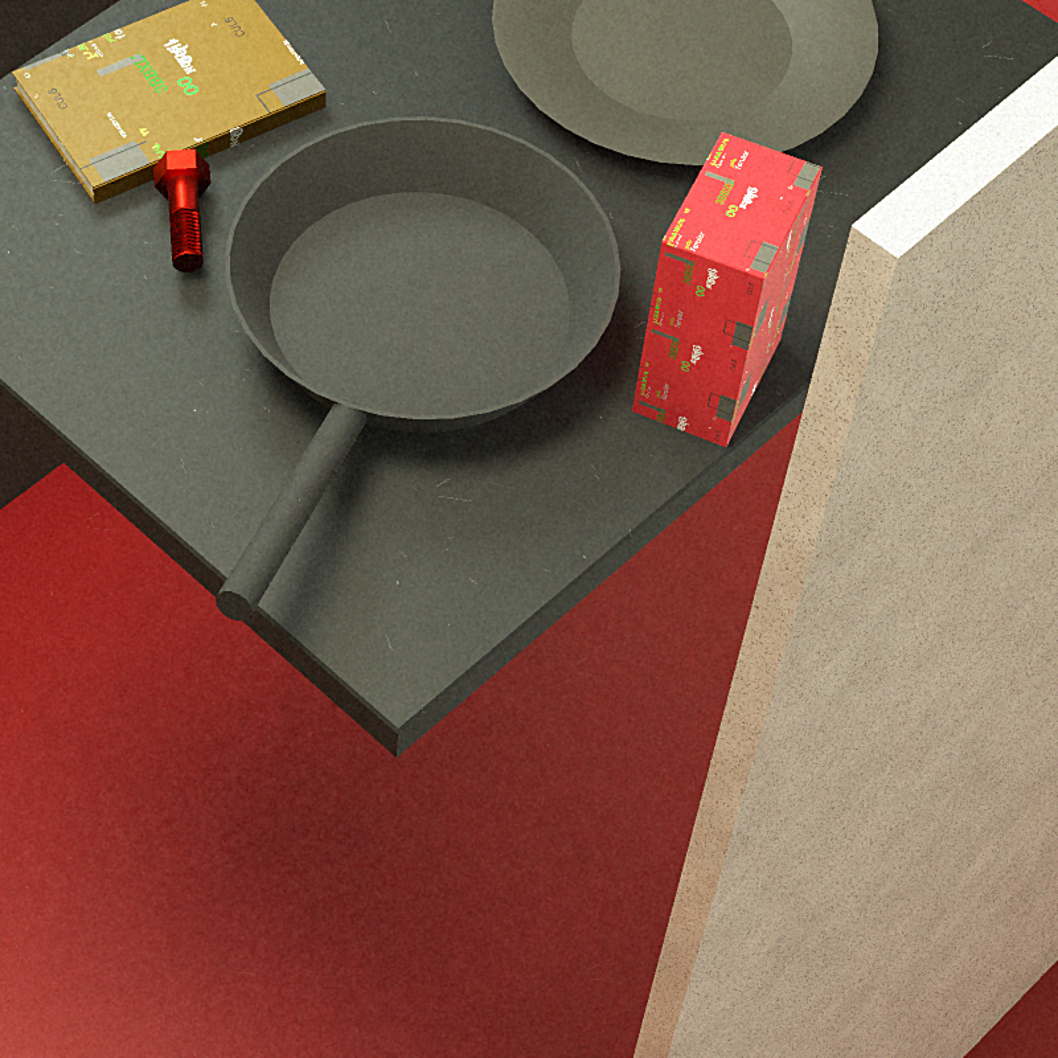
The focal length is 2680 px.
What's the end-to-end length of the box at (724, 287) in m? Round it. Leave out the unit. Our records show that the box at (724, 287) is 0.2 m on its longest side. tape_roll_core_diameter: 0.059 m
0.2
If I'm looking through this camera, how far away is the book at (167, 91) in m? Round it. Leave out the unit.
2
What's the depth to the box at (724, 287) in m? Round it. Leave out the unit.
1.7
